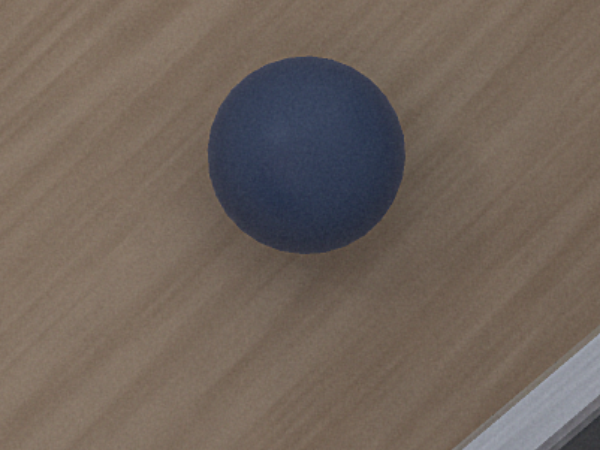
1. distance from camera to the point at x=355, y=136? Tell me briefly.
Looks like 0.473m.
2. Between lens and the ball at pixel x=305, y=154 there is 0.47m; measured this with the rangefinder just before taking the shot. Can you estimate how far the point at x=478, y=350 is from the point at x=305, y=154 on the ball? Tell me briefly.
0.068m
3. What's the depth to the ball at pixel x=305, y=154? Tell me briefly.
0.47m.
